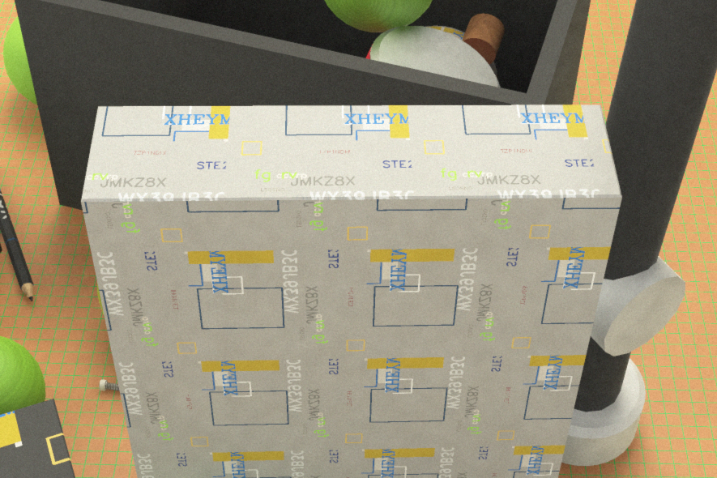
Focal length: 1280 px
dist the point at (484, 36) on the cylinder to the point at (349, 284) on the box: 34.1 cm
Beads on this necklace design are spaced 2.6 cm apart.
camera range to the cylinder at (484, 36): 82.3 cm
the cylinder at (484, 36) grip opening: 2.4 cm
